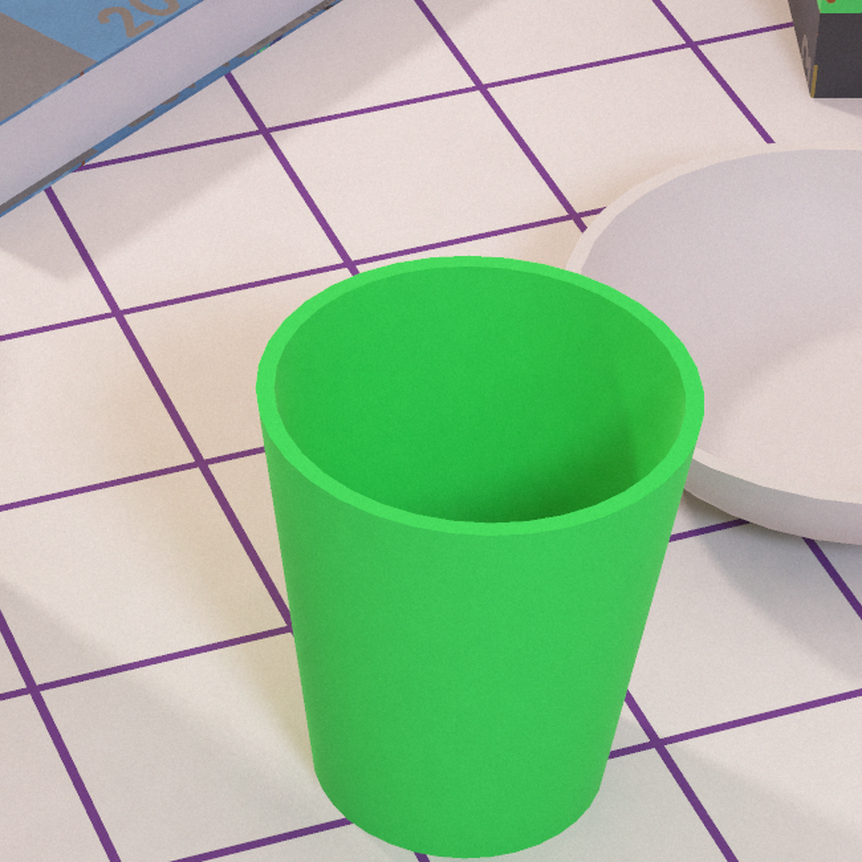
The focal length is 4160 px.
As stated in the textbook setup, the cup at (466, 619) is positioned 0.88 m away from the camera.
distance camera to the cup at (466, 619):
0.88 m
